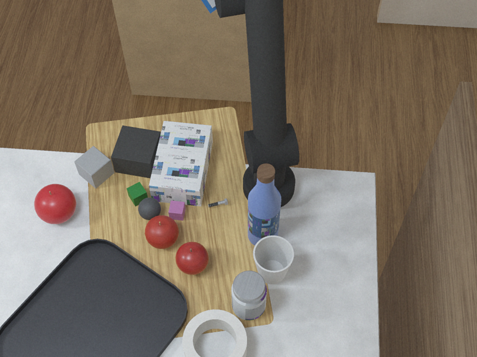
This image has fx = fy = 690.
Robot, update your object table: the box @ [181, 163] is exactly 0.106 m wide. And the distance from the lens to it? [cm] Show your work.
Actual span = 10.6 cm (given)
Opposite edges: (155, 158), (207, 167)
Span in pixels = √((207 - 155)² + (167 - 158)²) = 53 px
Depth = focal length · actual span / span in pixels = 690 · 10.6 / 53 = 138.0 cm
